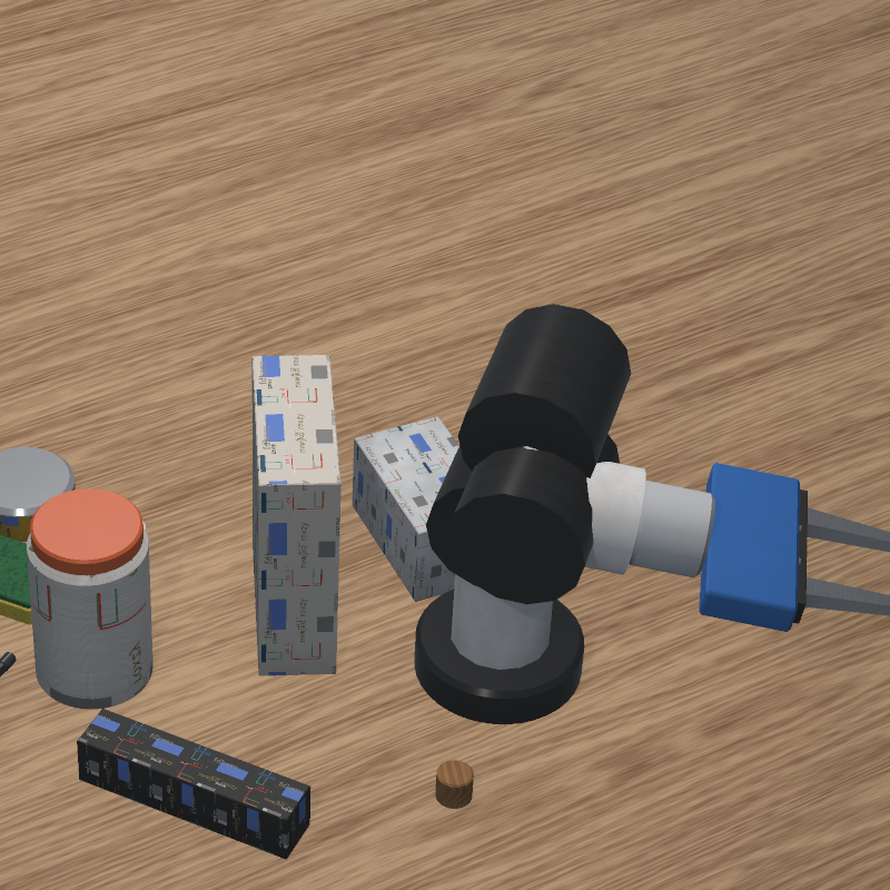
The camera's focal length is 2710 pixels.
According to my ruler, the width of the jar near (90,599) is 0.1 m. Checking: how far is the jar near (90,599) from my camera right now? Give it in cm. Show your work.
Real size ~ 10.0 cm (given)
Edges: (30, 601), (149, 596)
Size in the image = sqrt((149 - 30)**2 + (601 - 596)**2) = 119 px
Distance from the camera = focal length * real size / size in the image = 2710 * 10.0 / 119 = 227.7 cm
